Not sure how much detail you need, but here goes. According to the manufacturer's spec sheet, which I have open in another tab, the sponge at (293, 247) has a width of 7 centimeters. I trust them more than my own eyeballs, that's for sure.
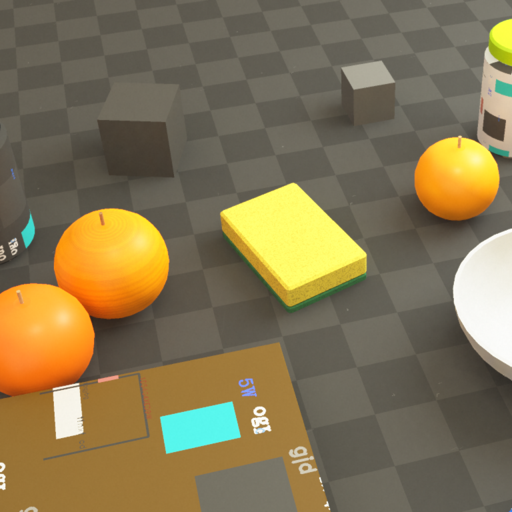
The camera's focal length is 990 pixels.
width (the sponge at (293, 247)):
7 centimeters
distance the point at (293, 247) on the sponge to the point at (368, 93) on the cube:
20 centimeters
